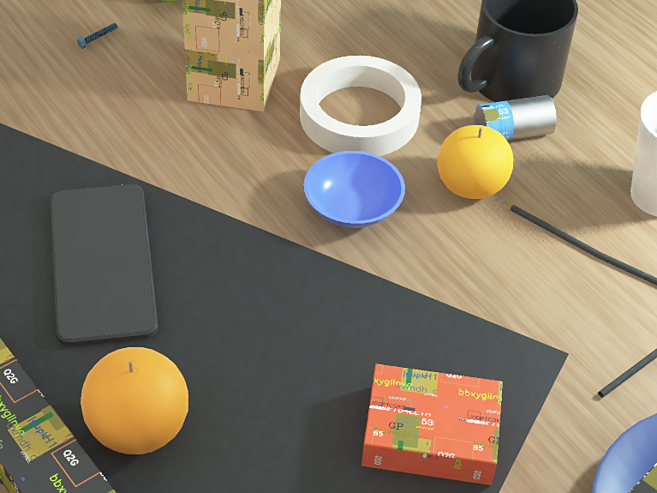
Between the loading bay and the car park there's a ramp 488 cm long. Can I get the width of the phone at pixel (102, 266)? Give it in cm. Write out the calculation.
Distance from the camera ≈ 106.3 cm
Endpoints: (53, 269), (150, 260)
Size in the image = sqrt((150 - 53)^2 + (269 - 260)^2) = 97 px
Focal length ≈ 1360 px
Real size = distance from the camera * size in the image / focal length = 106.3 * 97 / 1360 = 7.6 cm
